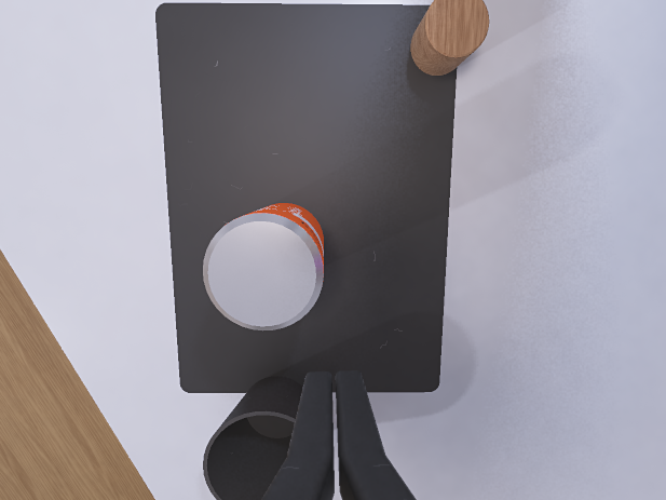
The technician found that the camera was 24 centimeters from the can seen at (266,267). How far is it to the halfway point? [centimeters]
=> 12
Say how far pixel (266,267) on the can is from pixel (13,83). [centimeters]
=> 32.7
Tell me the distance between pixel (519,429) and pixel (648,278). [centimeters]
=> 21
